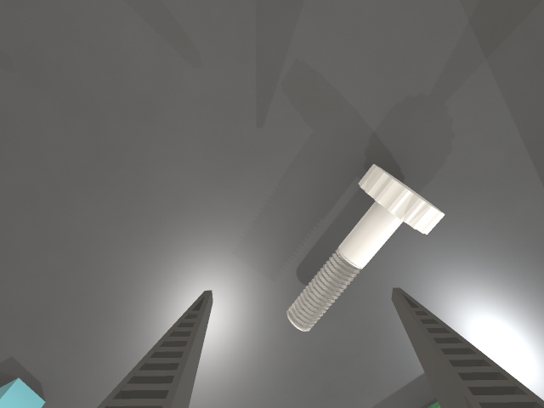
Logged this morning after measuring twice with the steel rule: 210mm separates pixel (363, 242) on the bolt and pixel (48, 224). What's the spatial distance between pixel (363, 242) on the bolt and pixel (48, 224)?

210mm

